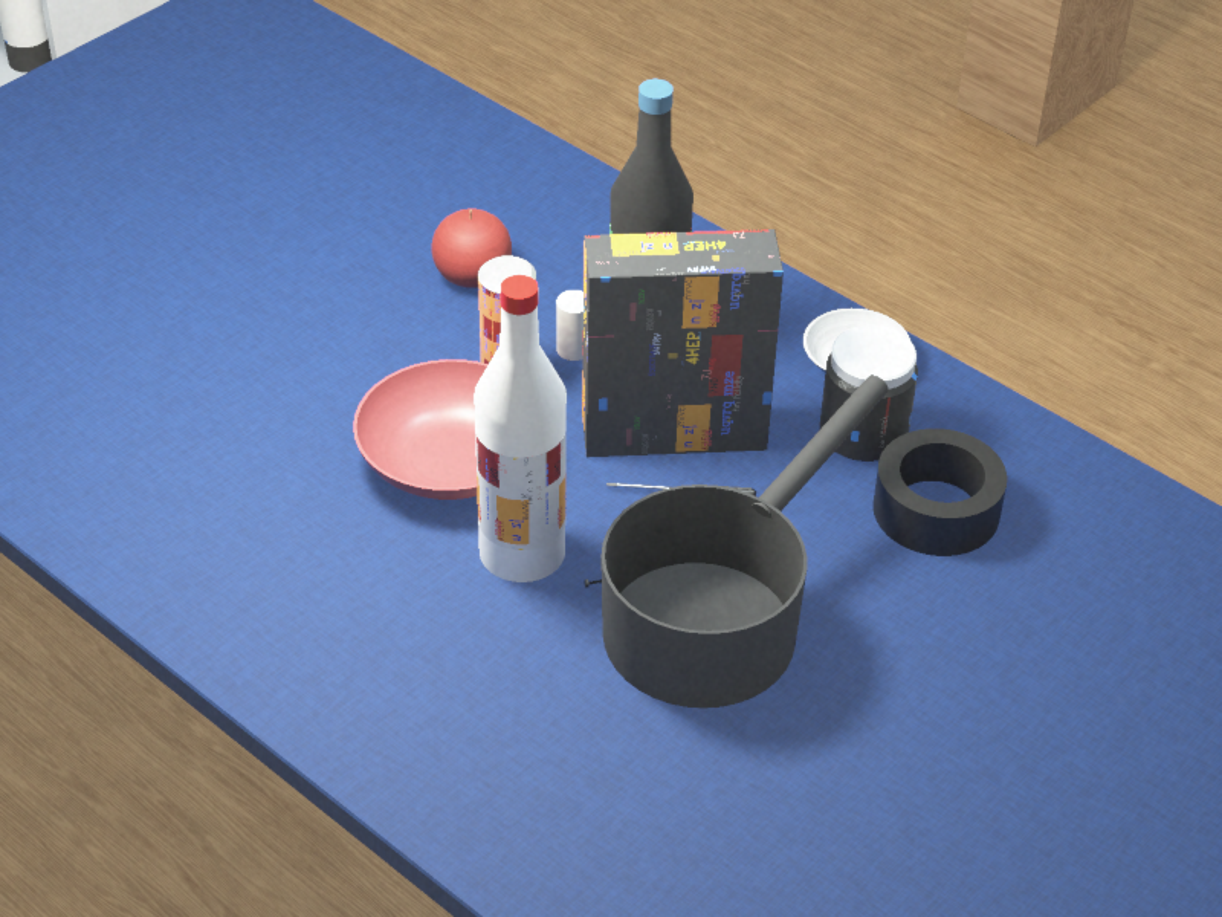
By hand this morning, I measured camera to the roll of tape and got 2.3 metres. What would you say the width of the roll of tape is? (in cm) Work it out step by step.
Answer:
Distance ≈ 230.0 cm (given)
Edges: (875, 483), (1002, 501)
Span in pixels = √((1002 - 875)² + (501 - 483)²) = 128 px
Focal length ≈ 2270 px
True span = distance · span in pixels / focal length = 230.0 · 128 / 2270 = 13.0 cm
